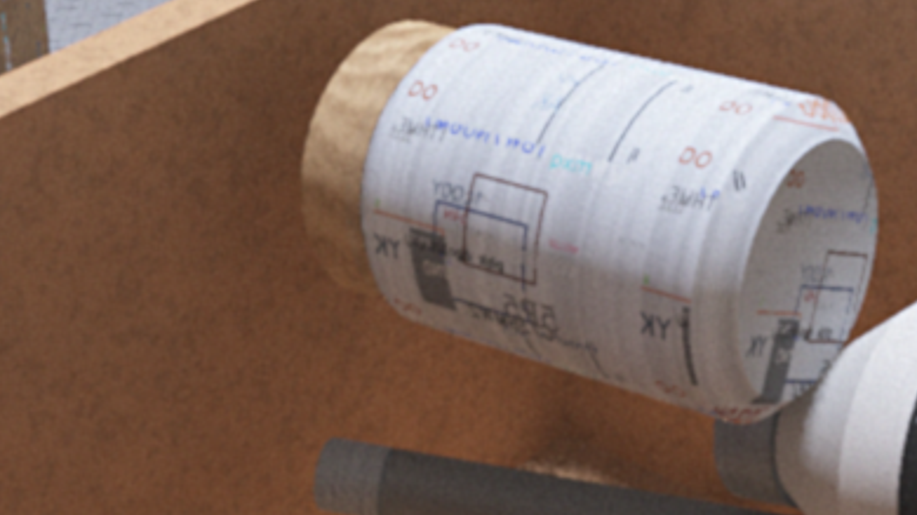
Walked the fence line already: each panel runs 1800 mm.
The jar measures 60 mm across.
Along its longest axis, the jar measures 110 mm.
